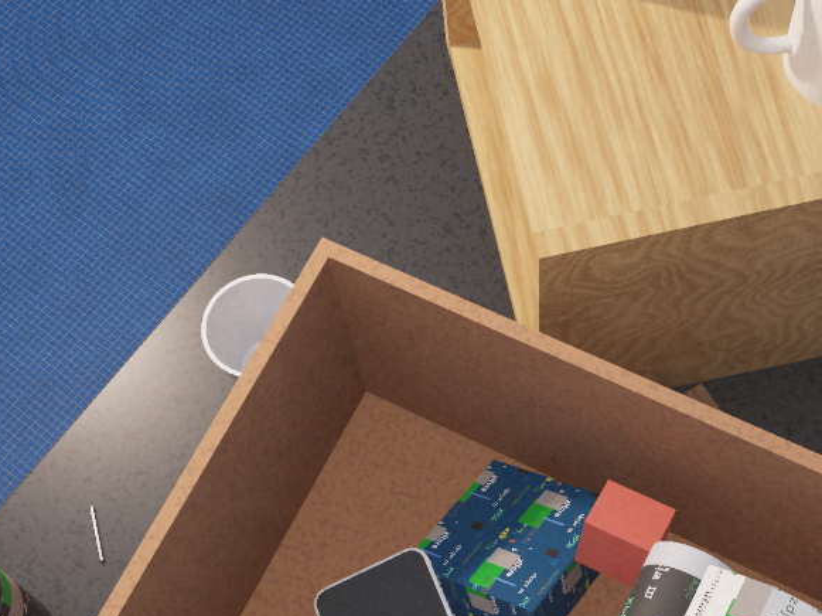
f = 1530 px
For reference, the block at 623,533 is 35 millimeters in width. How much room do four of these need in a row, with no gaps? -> 140 millimeters
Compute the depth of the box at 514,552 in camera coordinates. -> 830 millimeters
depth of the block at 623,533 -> 788 millimeters
